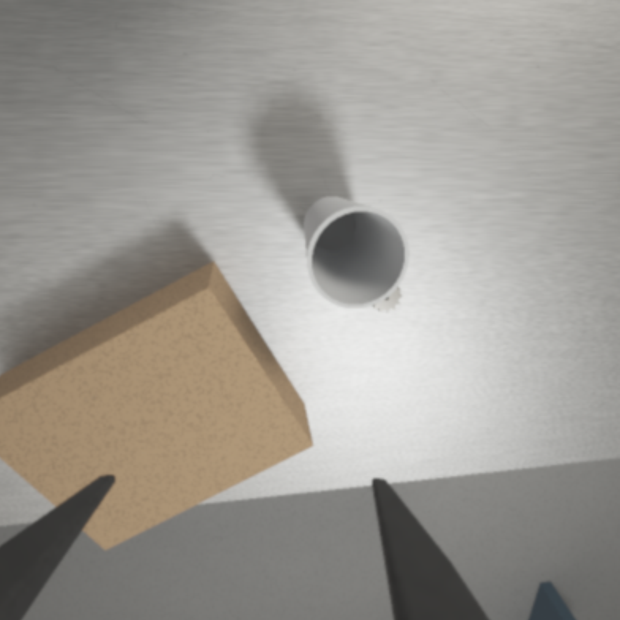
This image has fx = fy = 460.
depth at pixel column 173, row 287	15.8 inches
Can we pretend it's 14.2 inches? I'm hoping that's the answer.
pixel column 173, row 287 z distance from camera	15.8 inches
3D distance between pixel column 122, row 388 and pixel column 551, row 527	84.5 inches
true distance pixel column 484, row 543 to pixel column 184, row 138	81.9 inches
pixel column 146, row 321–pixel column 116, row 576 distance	69.6 inches
